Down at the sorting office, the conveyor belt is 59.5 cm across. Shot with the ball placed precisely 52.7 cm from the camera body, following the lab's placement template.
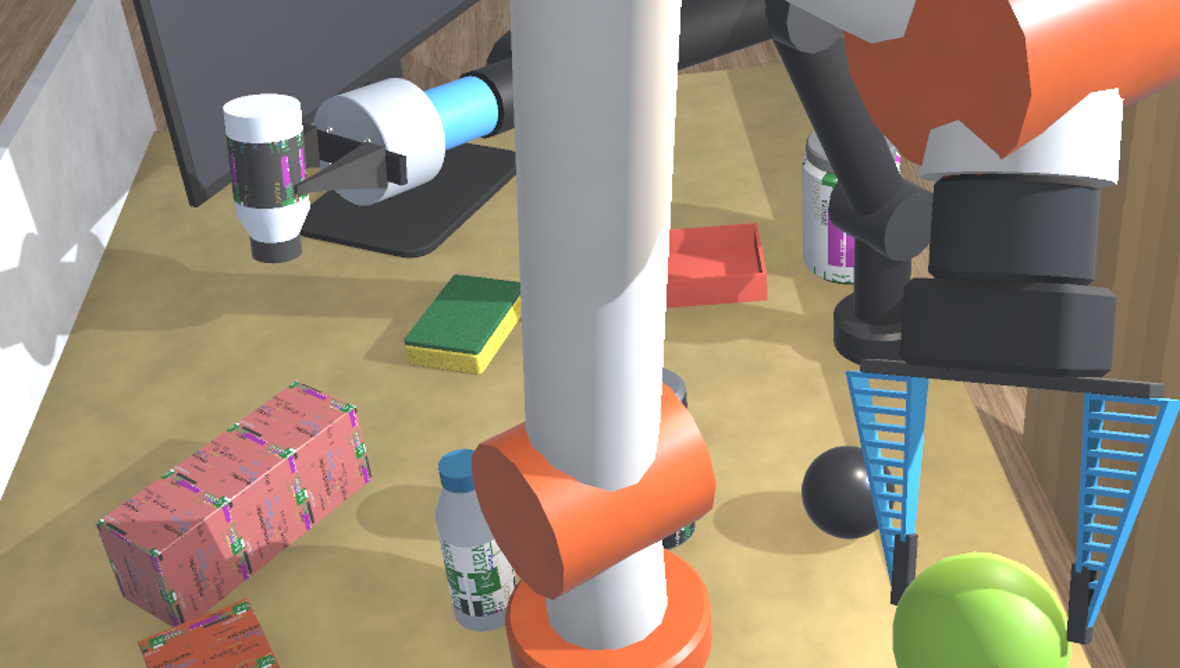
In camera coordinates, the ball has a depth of 52.7 cm.
